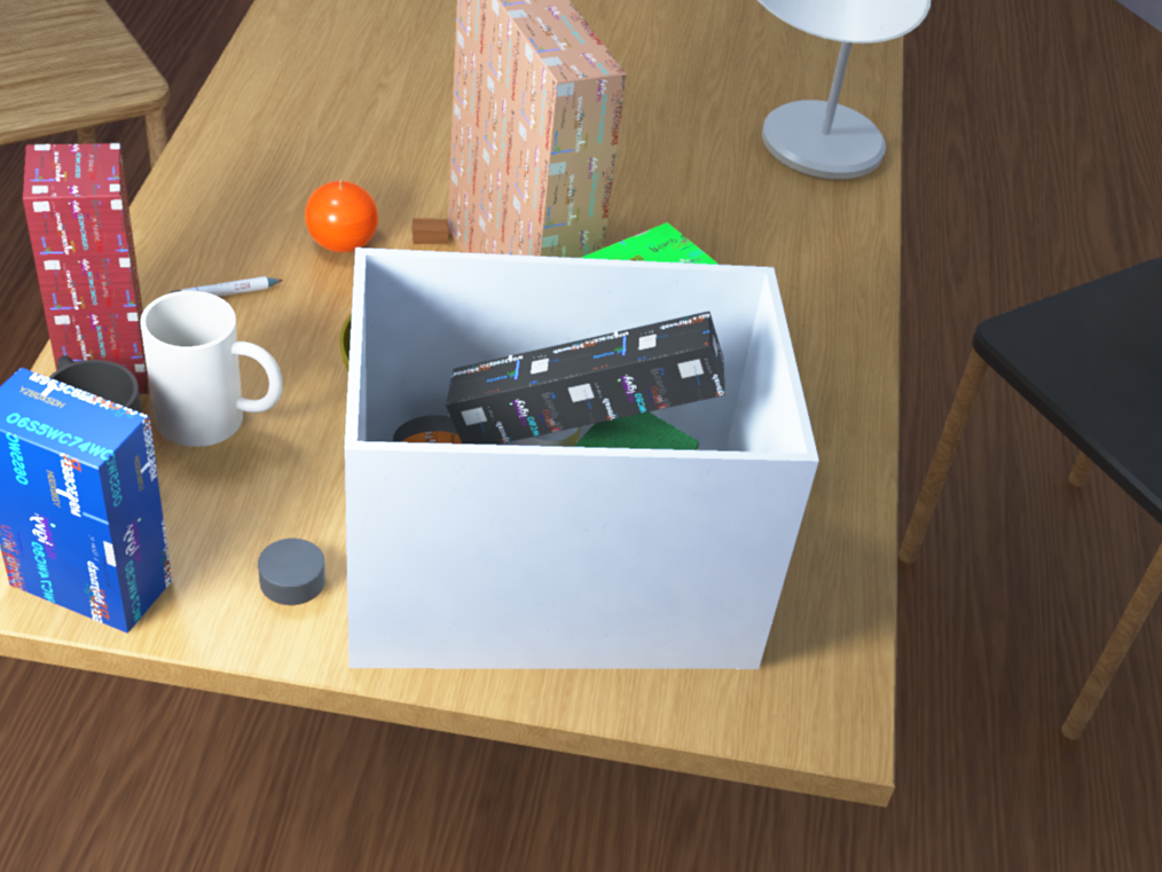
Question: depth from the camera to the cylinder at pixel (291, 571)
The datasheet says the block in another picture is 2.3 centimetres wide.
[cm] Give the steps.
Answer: True span ~ 4.7 cm
Edge pixels: (258, 571), (324, 571)
Apparent span = 324 - 258 = 66 px
Focal length ~ 1570 px
Depth = focal length * true span / apparent span = 1570 * 4.7 / 66 = 111.8 cm
